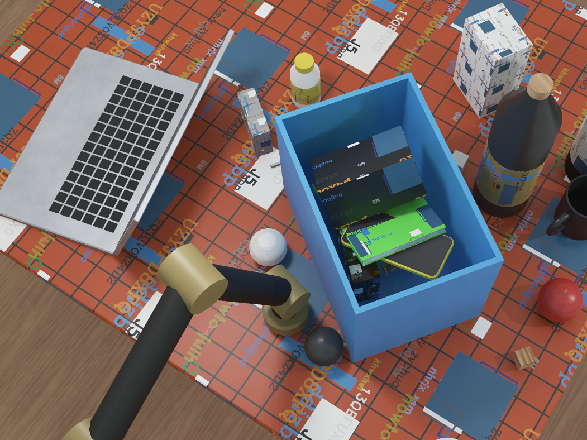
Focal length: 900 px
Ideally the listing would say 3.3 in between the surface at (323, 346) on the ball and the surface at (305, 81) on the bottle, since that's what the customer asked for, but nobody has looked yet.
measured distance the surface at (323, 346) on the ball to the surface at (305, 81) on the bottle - 16.6 in
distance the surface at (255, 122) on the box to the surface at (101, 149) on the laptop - 10.1 in
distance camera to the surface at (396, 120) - 52.5 in
